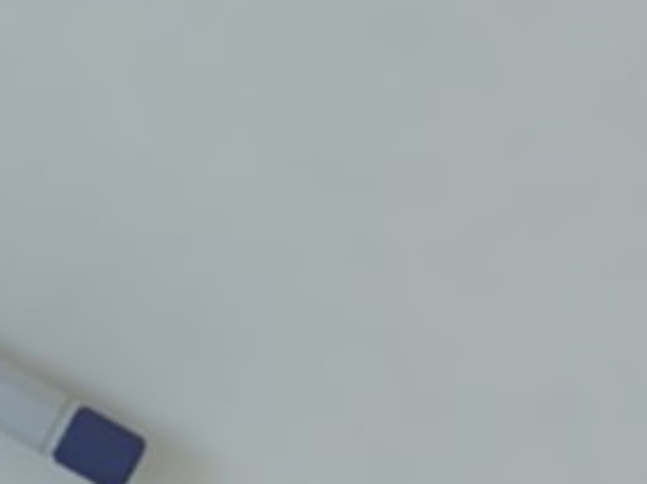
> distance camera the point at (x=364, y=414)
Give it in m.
It's roughly 0.175 m from the lens.
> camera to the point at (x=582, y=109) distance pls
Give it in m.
It's 0.184 m away.
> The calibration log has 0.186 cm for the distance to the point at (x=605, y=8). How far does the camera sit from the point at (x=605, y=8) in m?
I think there's been a mix-up: it looks like 0.186 m, not 0.186 cm.
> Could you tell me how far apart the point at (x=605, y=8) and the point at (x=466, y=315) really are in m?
That's roughly 0.056 m.
